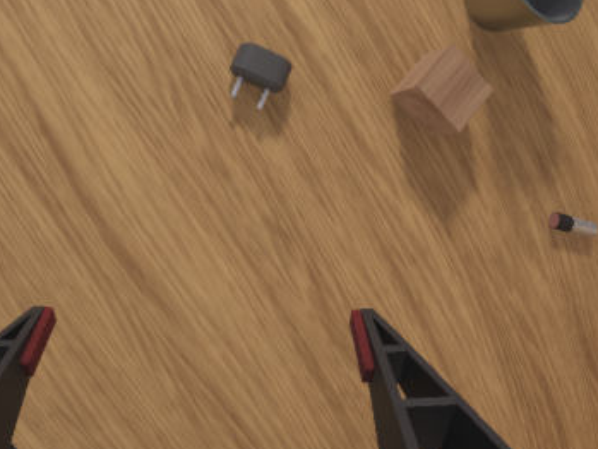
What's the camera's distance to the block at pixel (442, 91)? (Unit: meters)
In camera coordinates, the block at pixel (442, 91) has a depth of 0.363 metres.
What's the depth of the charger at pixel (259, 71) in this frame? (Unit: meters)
The camera is separated from the charger at pixel (259, 71) by 0.35 metres.
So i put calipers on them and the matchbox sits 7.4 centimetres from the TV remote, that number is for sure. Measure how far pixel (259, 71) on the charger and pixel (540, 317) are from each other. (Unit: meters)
The distance from pixel (259, 71) on the charger to pixel (540, 317) is 0.314 metres.
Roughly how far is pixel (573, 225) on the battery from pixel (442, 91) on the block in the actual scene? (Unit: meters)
As the crow flies, pixel (573, 225) on the battery to pixel (442, 91) on the block is 0.178 metres.
